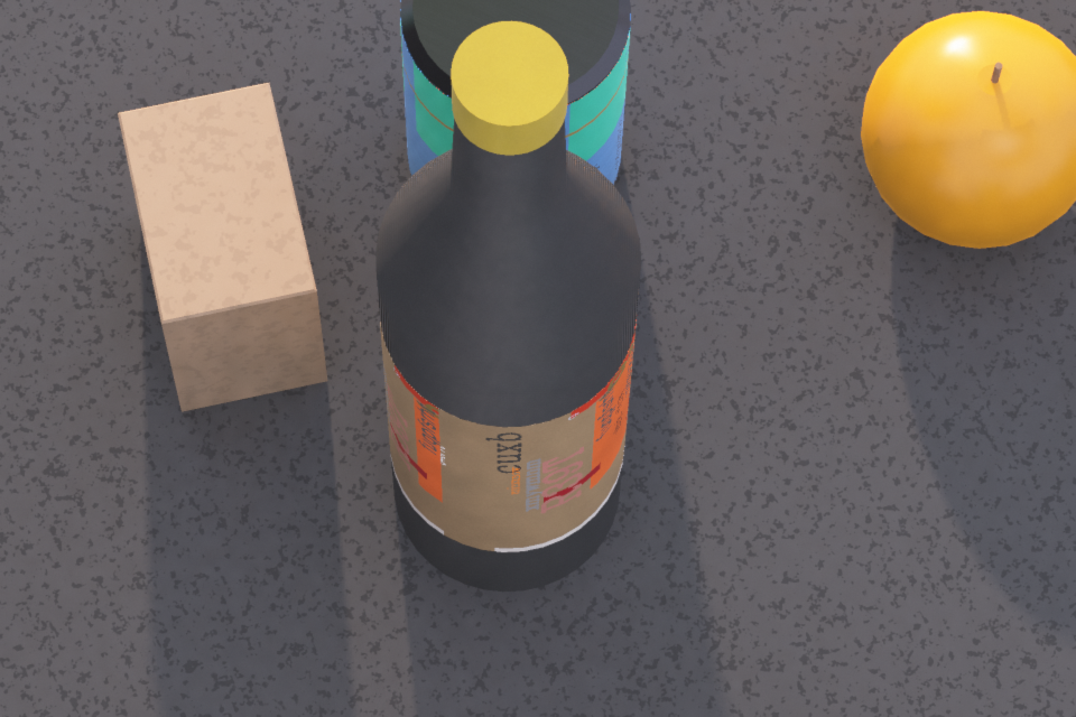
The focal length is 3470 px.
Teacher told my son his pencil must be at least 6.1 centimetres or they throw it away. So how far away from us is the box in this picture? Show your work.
Real span ≈ 10.5 cm
Edges: (195, 98), (257, 395)
Apparent span = √((257 - 195)² + (395 - 98)²) = 303 px
Depth = focal length · real span / apparent span = 3470 · 10.5 / 303 = 120.2 cm
